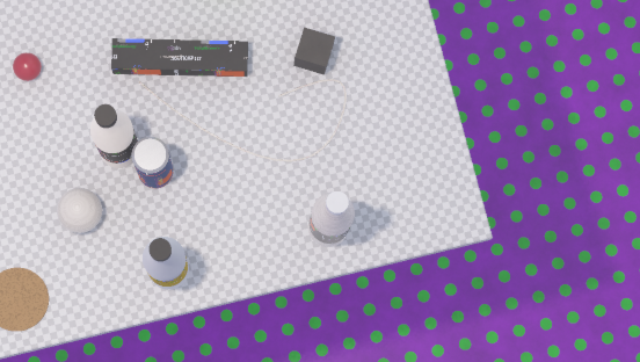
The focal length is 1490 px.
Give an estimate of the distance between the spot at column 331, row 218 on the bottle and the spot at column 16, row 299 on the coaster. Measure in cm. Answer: 50 cm
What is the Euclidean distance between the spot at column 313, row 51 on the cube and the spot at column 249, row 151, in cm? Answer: 18 cm
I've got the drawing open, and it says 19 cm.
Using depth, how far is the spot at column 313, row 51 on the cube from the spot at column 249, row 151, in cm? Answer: 19 cm
